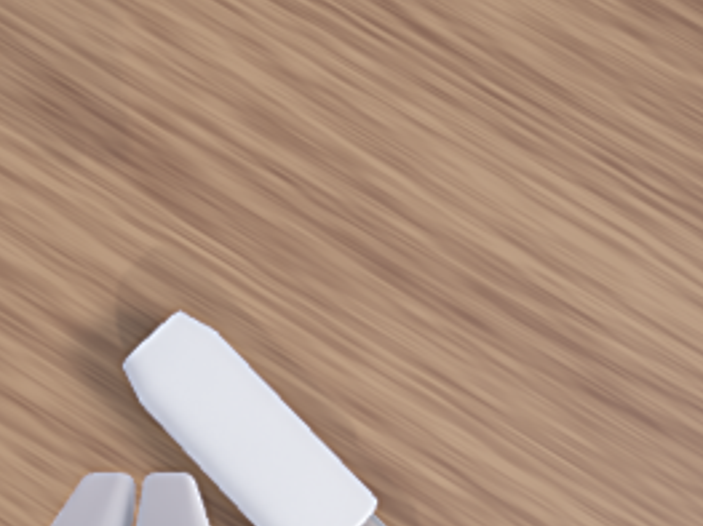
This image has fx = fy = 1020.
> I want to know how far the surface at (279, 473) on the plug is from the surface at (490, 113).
0.074 m
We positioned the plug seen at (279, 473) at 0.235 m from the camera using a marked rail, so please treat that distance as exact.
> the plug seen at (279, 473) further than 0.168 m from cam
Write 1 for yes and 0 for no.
1
